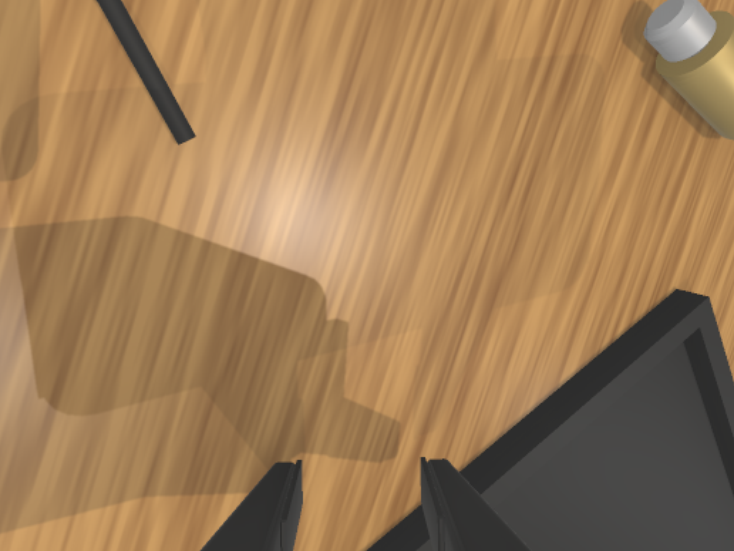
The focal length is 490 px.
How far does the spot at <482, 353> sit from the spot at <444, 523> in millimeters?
56 mm.
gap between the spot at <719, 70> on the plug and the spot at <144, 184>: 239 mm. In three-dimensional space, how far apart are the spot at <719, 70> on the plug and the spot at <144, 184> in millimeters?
239 mm.
